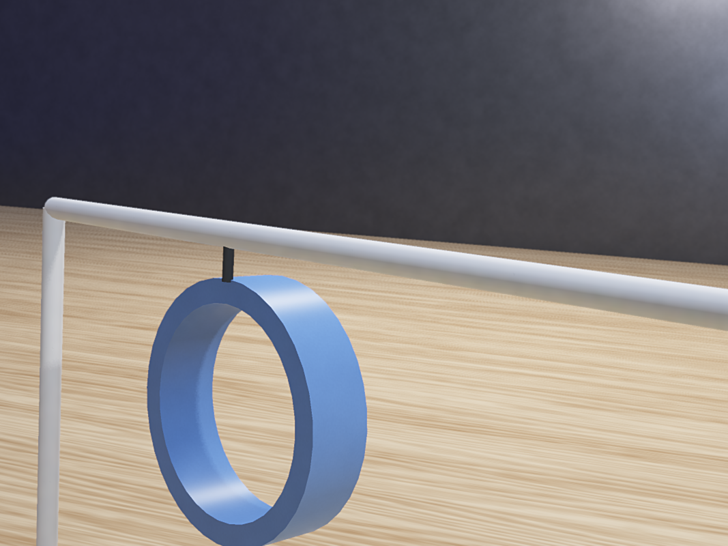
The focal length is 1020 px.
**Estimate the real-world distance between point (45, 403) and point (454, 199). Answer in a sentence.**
That's roughly 111.4 inches.

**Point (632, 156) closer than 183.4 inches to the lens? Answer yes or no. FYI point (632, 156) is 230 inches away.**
No

